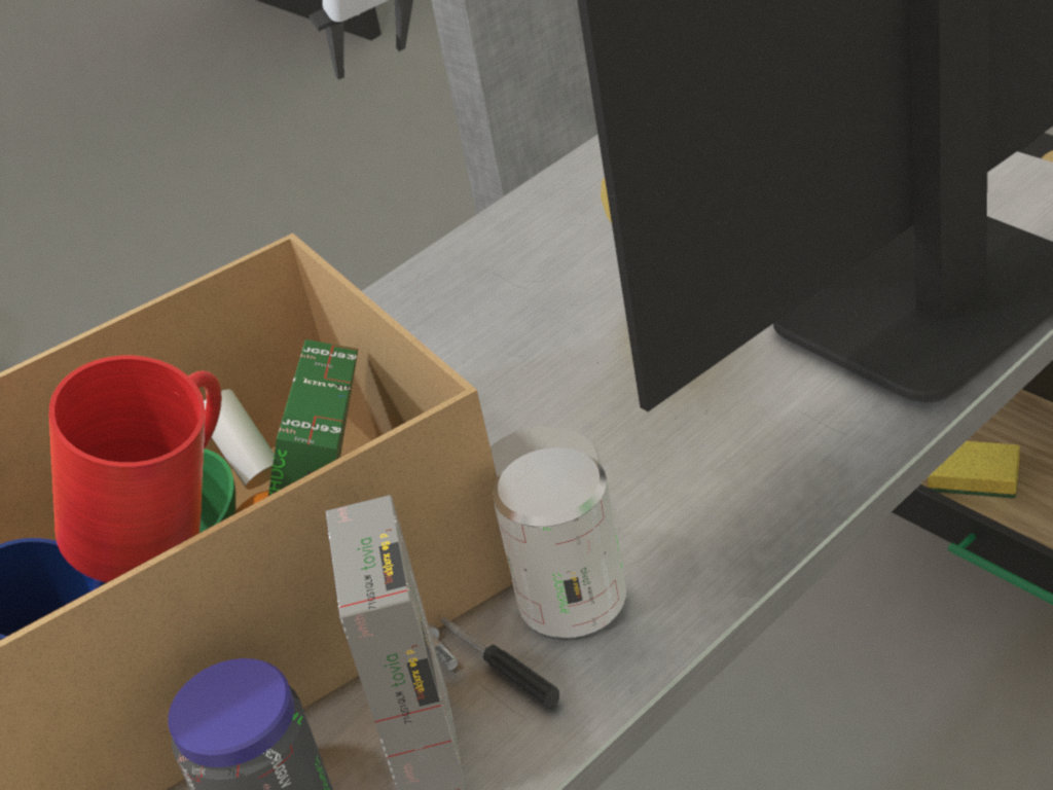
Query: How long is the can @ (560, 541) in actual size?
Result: About 0.126 m, I think.
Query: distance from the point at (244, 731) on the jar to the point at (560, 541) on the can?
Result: The distance is about 0.231 m.
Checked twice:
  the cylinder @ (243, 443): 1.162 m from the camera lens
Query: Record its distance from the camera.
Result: It's 1.162 m.
